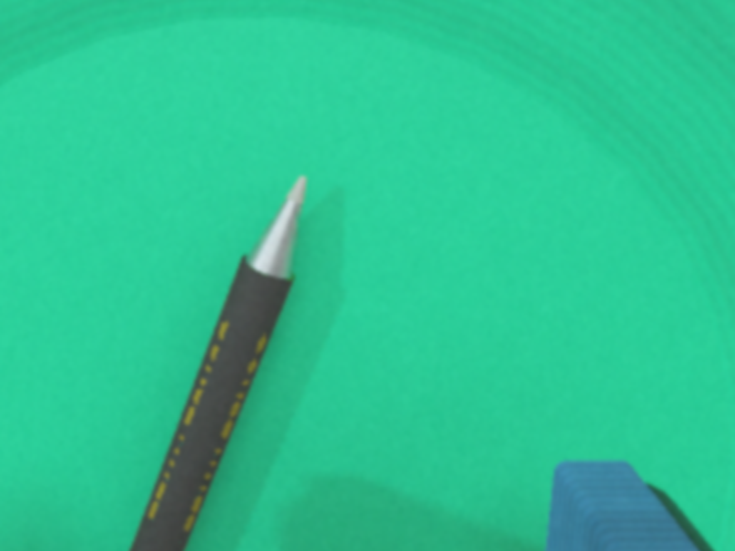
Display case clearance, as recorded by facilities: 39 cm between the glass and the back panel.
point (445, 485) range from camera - 14.7 cm.
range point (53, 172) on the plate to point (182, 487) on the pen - 4.7 cm.
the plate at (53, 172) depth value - 13 cm.
